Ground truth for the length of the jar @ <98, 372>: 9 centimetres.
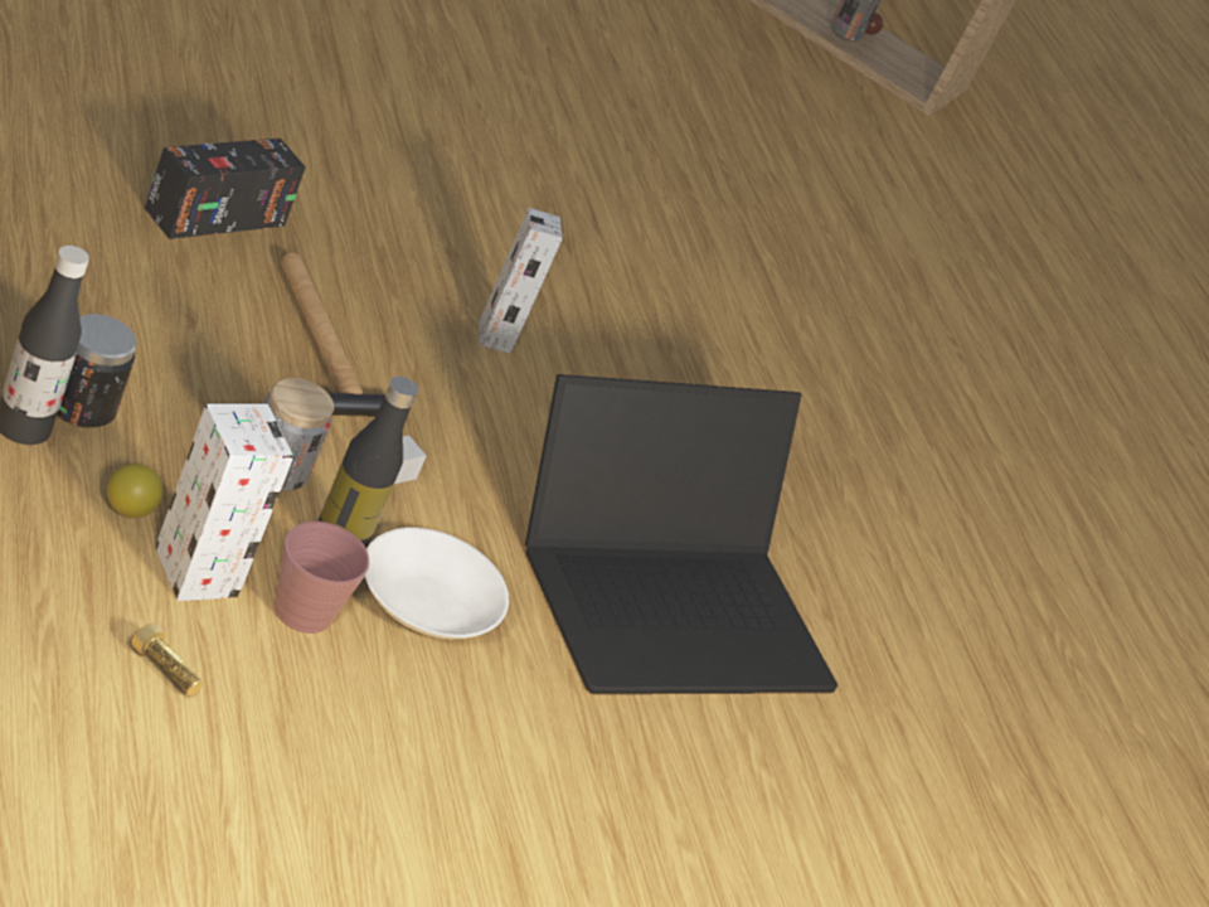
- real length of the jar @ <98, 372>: 9 centimetres
